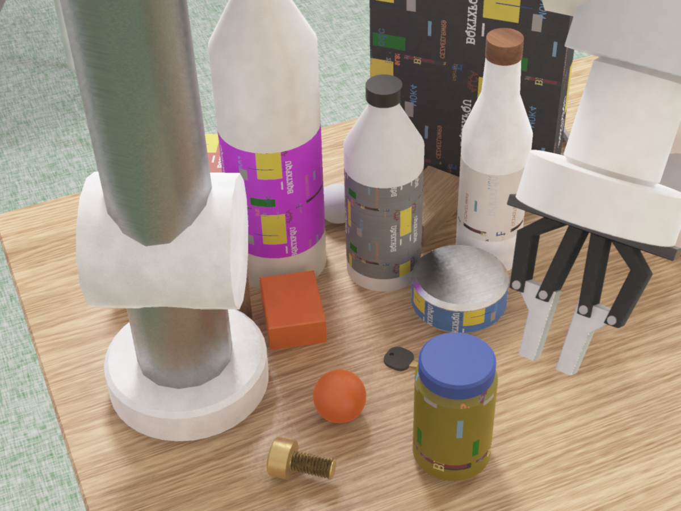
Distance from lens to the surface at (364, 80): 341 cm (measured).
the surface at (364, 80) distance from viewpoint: 341 cm
